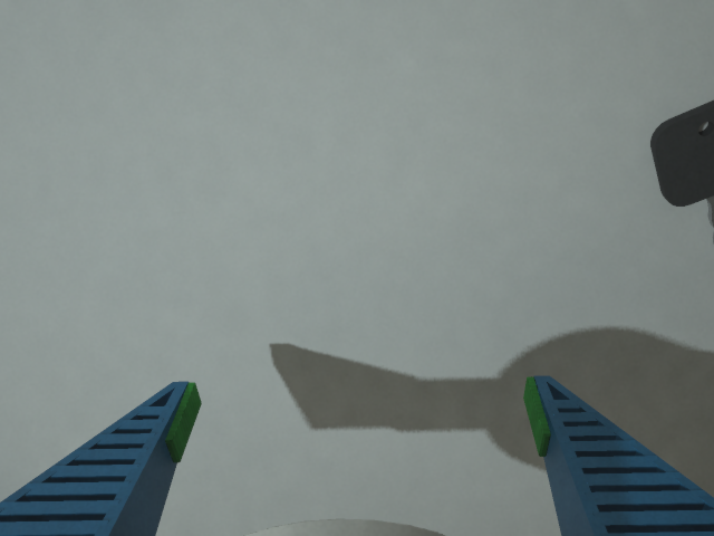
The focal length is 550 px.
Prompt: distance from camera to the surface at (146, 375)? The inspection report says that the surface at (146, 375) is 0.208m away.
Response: 0.208m

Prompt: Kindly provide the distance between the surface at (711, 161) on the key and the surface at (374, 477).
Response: 0.177m

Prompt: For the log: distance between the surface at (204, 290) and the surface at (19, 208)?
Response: 0.058m

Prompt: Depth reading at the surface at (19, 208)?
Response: 0.17m

